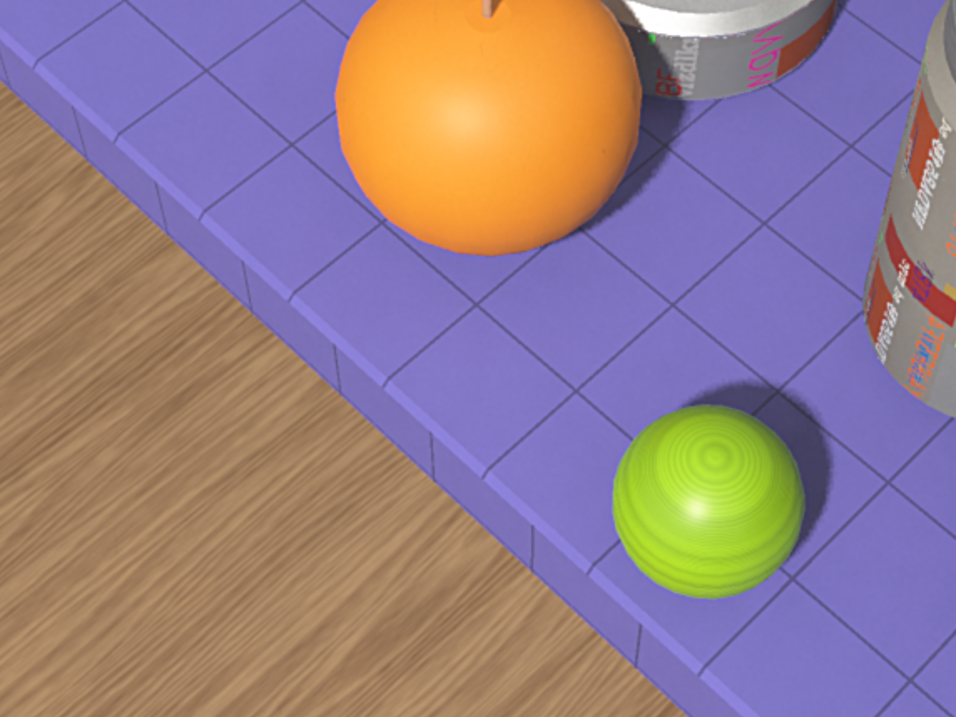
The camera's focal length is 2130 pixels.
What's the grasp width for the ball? Roughly 4.1 centimetres.
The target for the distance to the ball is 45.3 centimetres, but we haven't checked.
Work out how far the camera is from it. Roughly 45.5 centimetres.
